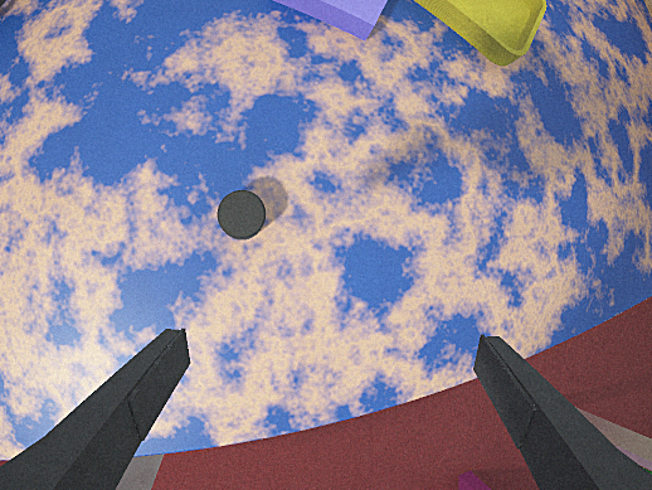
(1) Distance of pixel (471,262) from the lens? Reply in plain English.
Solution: 32 centimetres, roughly.
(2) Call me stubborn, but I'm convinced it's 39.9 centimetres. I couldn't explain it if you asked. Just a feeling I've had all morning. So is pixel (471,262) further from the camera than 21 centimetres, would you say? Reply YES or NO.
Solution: YES
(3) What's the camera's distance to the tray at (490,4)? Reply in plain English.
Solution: Somewhere near 33.4 centimetres.
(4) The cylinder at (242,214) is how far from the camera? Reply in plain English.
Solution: Looks like 25.1 centimetres.
